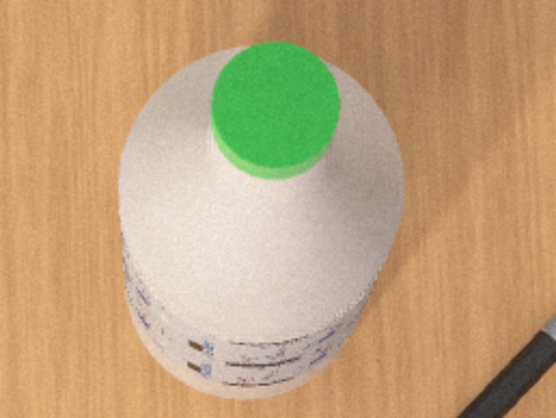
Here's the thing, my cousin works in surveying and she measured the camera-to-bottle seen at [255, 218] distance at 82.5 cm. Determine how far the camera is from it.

82.5 cm

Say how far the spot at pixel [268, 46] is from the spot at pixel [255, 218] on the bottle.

6.9 cm

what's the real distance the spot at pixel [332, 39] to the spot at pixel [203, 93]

21.8 cm

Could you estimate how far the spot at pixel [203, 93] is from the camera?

84.7 cm

